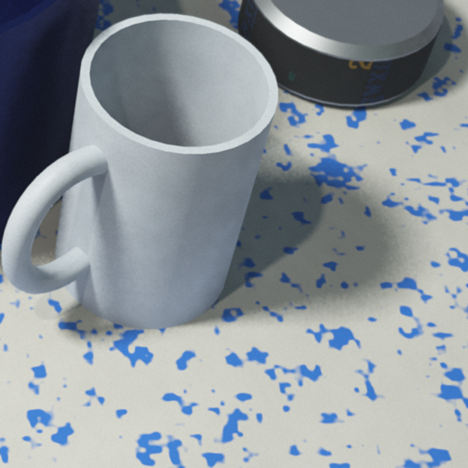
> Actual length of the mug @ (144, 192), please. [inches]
about 4.5 inches
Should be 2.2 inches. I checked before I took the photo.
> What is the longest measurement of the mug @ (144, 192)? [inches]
2.2 inches
